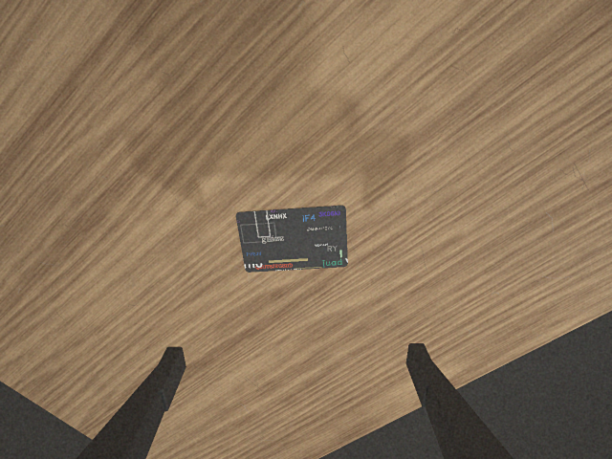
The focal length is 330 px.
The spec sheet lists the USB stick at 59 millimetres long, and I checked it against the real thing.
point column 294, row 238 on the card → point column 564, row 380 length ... 1380 millimetres
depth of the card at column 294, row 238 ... 263 millimetres
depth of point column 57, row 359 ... 323 millimetres
